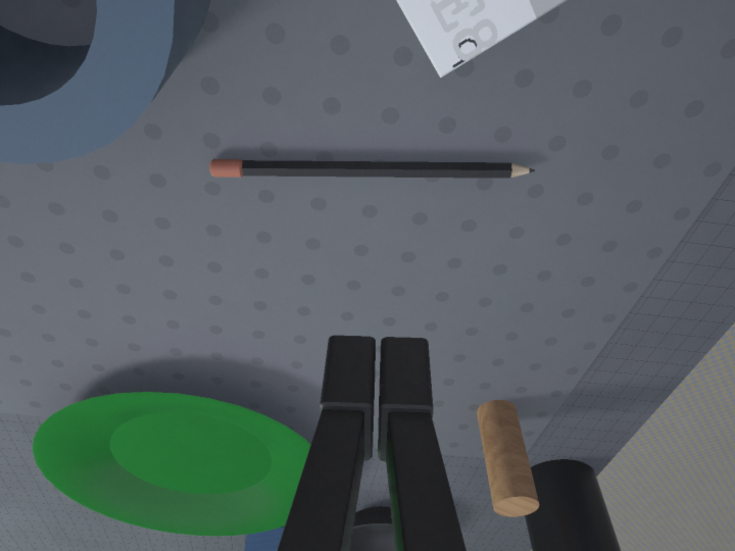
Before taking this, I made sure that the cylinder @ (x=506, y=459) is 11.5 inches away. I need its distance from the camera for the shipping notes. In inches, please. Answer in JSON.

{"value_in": 11.5}

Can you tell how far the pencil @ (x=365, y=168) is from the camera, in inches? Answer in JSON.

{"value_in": 8.2}

